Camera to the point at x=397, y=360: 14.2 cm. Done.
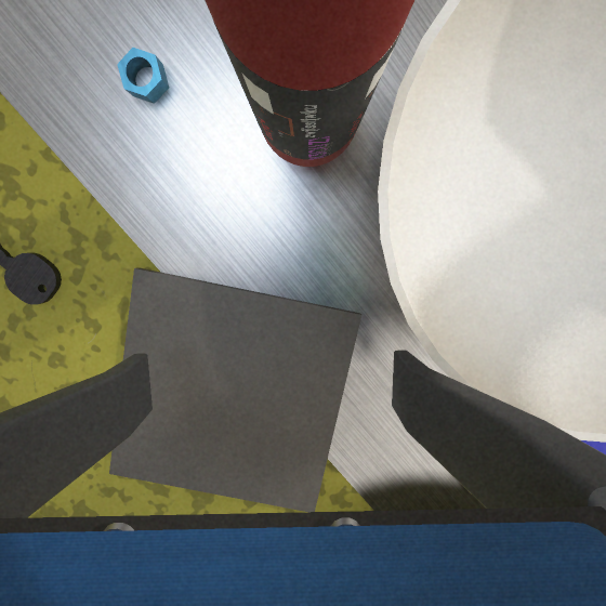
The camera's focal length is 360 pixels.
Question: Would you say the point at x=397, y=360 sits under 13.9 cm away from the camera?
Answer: no

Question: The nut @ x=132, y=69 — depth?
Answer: 15.6 cm

